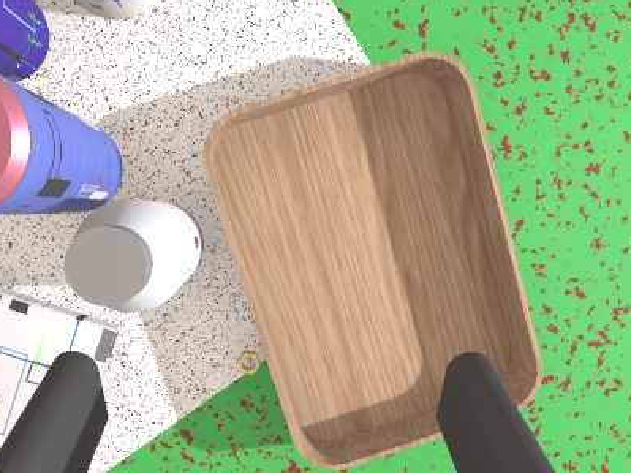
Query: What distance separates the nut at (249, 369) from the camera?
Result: around 30.8 centimetres
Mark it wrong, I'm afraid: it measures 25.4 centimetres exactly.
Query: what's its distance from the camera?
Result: 25.4 centimetres
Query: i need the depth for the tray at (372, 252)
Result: around 26 centimetres
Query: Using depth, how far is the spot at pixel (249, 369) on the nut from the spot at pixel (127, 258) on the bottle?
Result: around 12.5 centimetres
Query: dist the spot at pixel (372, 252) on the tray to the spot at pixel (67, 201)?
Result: around 14.6 centimetres
